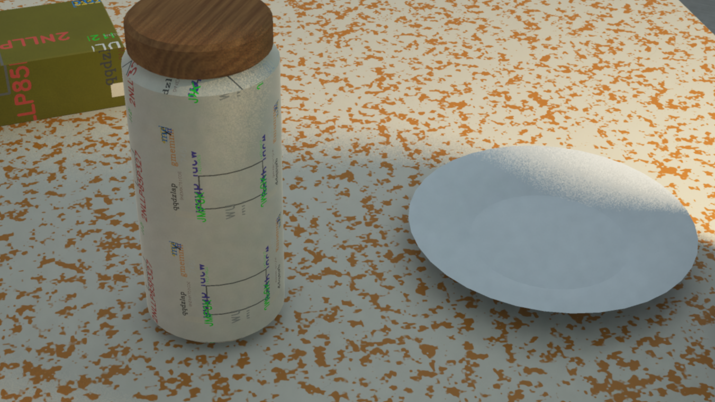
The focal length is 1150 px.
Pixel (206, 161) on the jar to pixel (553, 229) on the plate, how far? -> 21.5 cm.
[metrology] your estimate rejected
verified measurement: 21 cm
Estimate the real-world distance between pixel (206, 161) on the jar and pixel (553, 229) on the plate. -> 21 cm.
